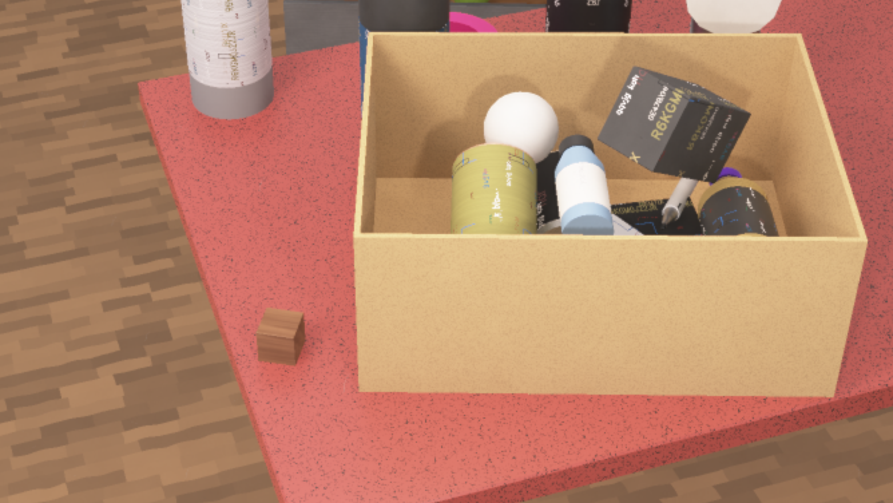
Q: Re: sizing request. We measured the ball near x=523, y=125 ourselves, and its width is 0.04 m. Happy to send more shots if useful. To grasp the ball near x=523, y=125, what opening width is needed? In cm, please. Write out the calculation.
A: True span: about 4.0 cm (your figure)
No estimate is needed, so the answer is 4.0 cm.
